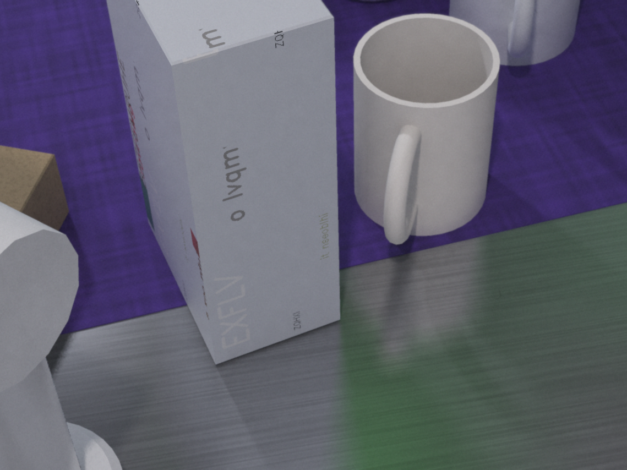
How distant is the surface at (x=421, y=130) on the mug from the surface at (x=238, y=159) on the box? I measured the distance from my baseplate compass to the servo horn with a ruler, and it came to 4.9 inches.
4.5 inches
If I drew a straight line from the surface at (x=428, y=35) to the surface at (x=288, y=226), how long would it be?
5.5 inches
